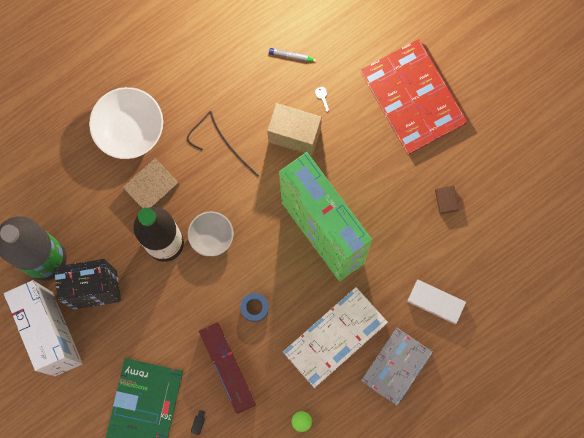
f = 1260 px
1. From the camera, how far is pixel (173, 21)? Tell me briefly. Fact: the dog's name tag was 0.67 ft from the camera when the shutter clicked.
Pixel (173, 21) has a depth from the camera of 8.5 ft.
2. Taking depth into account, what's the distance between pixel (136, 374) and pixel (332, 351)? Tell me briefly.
Straight-line distance, pixel (136, 374) to pixel (332, 351): 1.3 ft.
